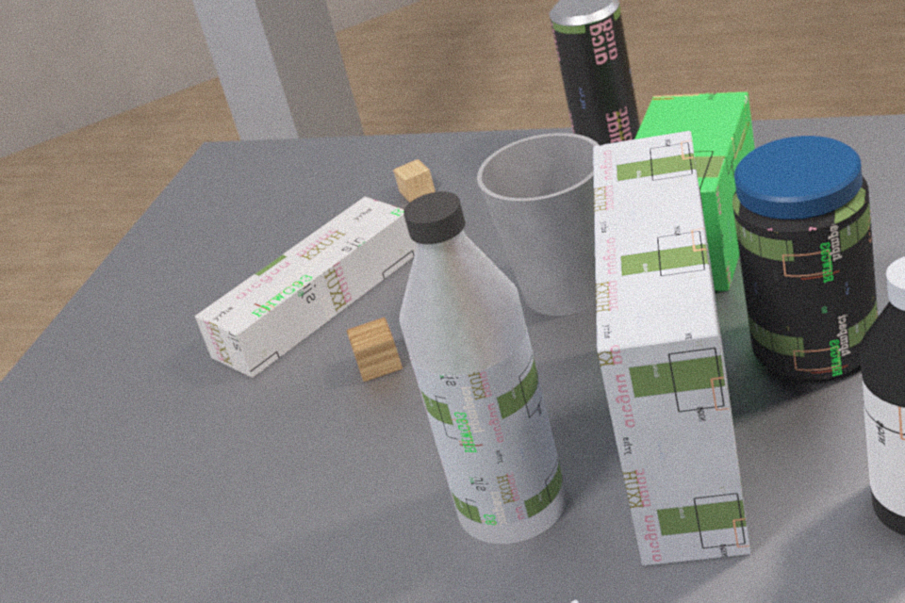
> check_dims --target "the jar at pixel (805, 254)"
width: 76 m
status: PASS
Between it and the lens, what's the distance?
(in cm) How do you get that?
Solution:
76 m can't be right, so I'll go by the picture.
True size ≈ 7.6 cm
Opposite edges: (740, 262), (873, 253)
Size in pixels = sqrt((873 - 740)^2 + (262 - 253)^2) = 133 px
Focal length ≈ 1450 px
Depth = focal length * true size / size in pixels = 1450 * 7.6 / 133 = 82.9 cm
